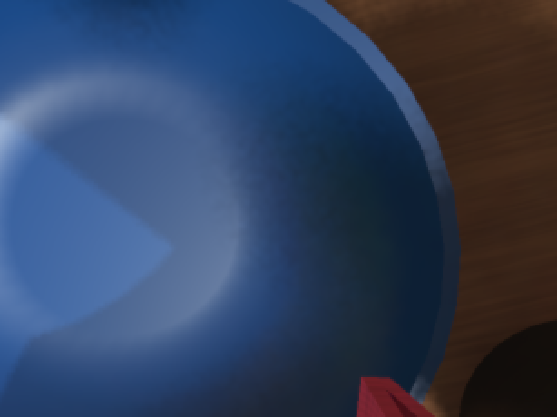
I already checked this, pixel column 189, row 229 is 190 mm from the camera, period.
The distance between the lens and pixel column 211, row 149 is 186 mm.
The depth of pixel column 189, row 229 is 190 mm.
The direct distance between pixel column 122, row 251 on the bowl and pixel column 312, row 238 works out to 37 mm.
